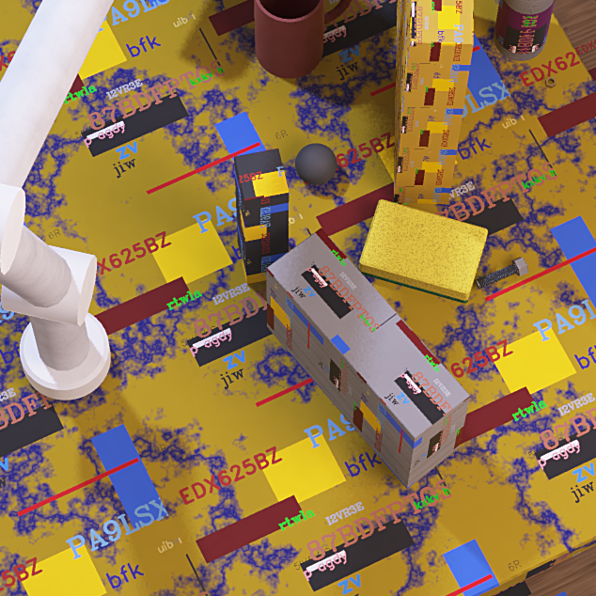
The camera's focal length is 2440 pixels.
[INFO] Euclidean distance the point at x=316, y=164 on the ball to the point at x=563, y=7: 3.3 ft.
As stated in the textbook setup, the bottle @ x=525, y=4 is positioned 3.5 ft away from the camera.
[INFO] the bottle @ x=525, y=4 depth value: 3.5 ft.
